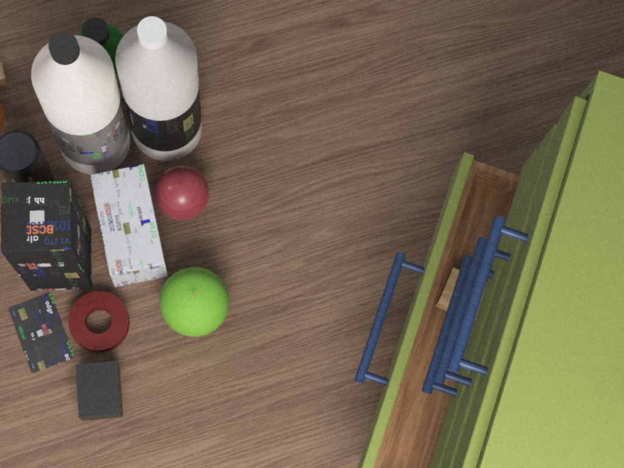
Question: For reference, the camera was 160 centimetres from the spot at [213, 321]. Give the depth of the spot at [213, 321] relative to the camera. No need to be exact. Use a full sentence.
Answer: The depth at the spot at [213, 321] is 160 centimetres.

